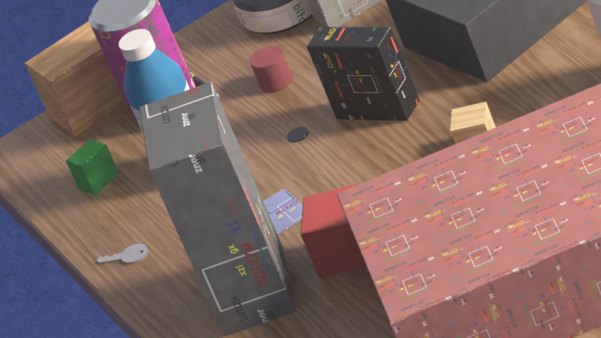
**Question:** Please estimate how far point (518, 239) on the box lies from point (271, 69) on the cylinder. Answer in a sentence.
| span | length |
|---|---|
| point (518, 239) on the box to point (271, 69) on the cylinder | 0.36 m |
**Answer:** In the real scene, point (518, 239) on the box and point (271, 69) on the cylinder are separated by 0.36 m, point to point.

